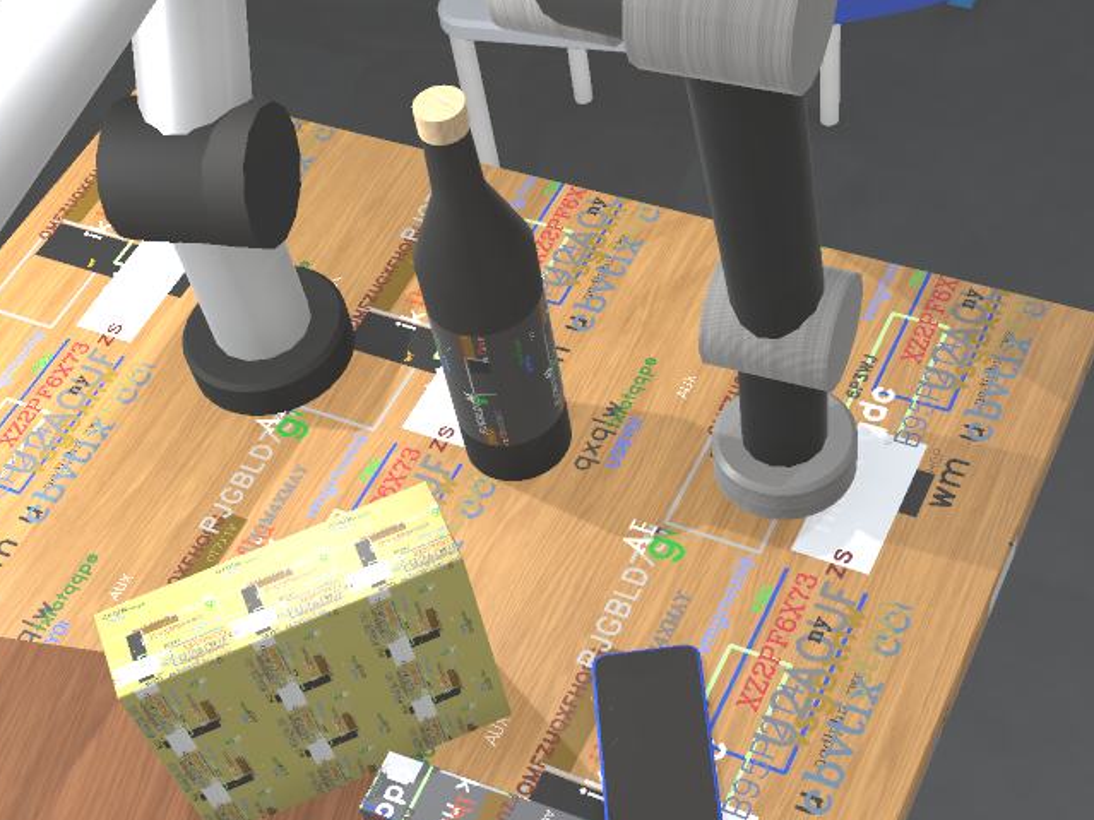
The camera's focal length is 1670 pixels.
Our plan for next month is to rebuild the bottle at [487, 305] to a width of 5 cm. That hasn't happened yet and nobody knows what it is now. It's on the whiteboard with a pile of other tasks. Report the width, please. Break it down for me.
Depth ≈ 101.7 cm
Opposite edges: (424, 298), (538, 267)
Size in pixels = √((538 - 424)² + (298 - 267)²) = 118 px
Actual size = depth × size in pixels / focal length = 101.7 × 118 / 1670 = 7.2 cm
